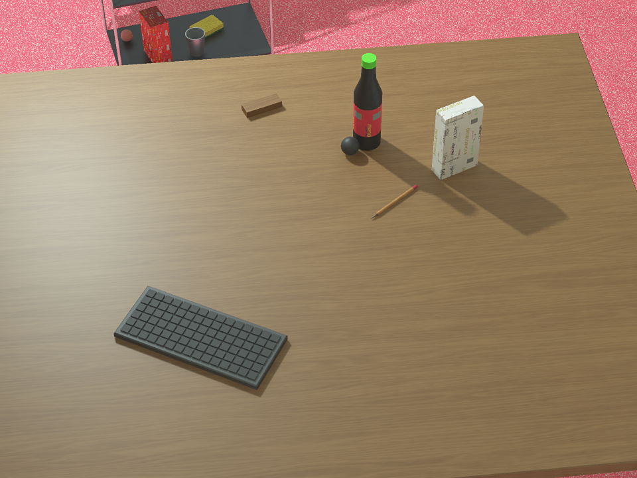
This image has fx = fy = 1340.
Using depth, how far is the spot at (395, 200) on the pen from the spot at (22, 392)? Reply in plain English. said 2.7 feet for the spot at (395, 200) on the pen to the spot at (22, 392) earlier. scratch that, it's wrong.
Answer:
2.8 feet
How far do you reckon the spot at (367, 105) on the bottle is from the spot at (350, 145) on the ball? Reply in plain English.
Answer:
Looks like 0.3 feet.
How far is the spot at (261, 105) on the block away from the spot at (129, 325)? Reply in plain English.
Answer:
Looks like 2.2 feet.
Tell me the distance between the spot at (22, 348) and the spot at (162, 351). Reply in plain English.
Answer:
They're about 0.9 feet apart.
